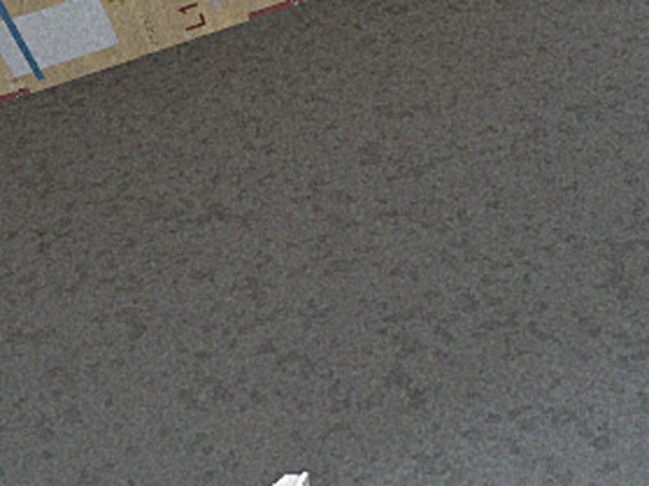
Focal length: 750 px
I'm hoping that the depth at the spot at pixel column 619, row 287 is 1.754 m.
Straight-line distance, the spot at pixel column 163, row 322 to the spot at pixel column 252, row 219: 0.09 m.
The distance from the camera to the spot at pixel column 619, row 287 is 0.385 m.
